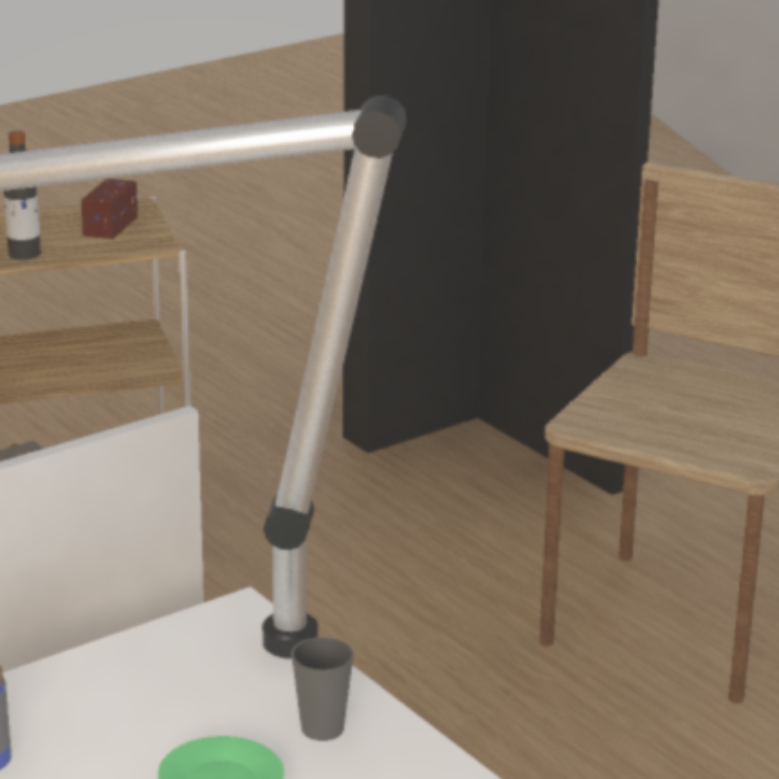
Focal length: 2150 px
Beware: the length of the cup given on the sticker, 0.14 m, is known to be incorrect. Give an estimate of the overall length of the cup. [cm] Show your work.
Depth ~ 264.9 cm
Edges: (321, 637), (321, 740)
Apparent size = 740 - 637 = 103 px
Real size = depth * apparent size / focal length = 264.9 * 103 / 2150 = 12.7 cm
